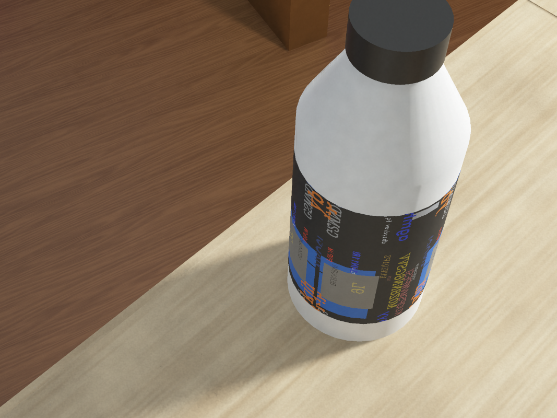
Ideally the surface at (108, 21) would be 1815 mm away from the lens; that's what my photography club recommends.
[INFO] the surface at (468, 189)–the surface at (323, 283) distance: 107 mm
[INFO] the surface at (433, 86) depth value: 260 mm
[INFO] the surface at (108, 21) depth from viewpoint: 2252 mm
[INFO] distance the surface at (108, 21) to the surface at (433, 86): 2099 mm
